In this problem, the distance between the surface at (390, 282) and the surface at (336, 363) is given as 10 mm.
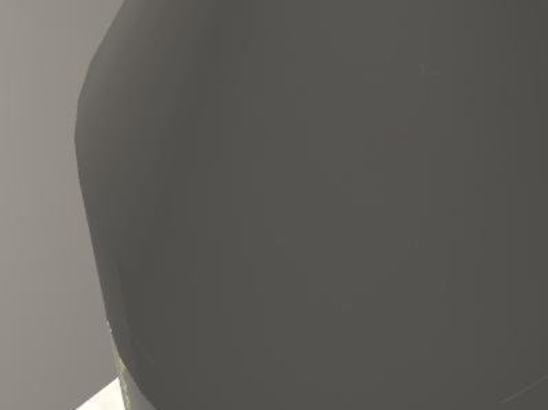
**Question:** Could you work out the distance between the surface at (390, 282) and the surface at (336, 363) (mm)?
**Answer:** 10 mm.

